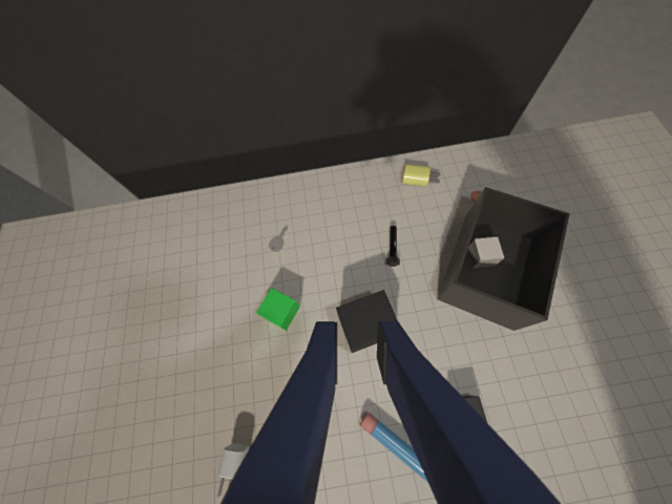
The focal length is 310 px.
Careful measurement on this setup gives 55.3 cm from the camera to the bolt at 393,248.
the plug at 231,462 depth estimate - 41.7 cm
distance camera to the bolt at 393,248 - 55.3 cm
